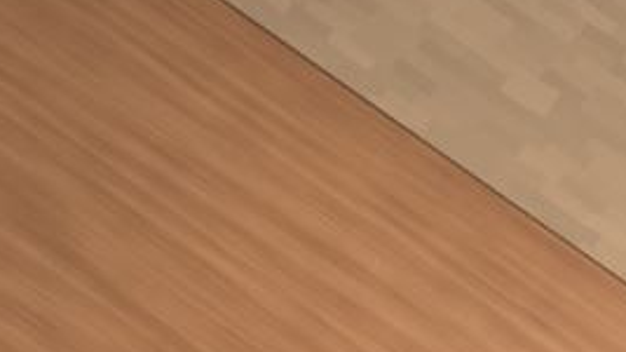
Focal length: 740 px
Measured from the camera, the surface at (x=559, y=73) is 36.3 inches away.
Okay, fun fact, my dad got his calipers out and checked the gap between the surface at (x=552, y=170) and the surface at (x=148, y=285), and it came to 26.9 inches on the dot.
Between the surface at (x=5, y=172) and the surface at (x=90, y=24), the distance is 3 inches.
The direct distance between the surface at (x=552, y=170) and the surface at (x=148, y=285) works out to 26.9 inches.
